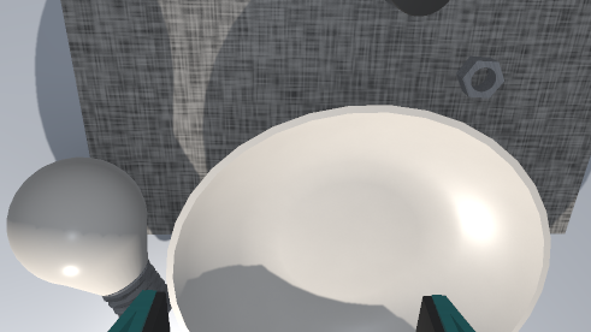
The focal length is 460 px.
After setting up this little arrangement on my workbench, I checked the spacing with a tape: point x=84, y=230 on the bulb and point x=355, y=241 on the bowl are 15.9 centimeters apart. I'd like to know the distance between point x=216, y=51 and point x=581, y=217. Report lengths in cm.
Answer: roughly 25.3 centimeters
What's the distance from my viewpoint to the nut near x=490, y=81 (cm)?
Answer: roughly 24.8 centimeters
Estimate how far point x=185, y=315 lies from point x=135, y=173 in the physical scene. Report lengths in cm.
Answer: roughly 8.9 centimeters
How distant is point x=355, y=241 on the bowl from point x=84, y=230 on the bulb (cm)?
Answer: 15.9 centimeters
